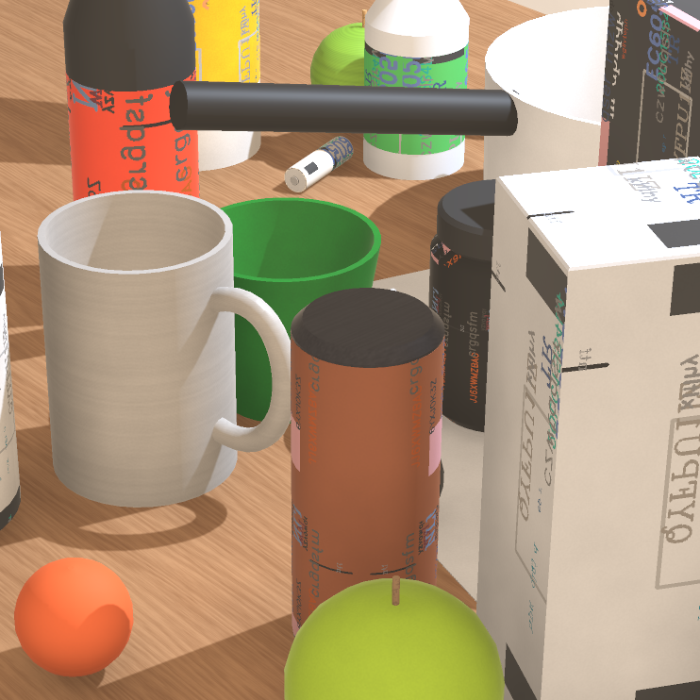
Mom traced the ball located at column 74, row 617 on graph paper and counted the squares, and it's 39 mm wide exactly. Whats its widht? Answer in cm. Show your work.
True size: about 3.9 cm (your figure)
Answer: 3.9 cm
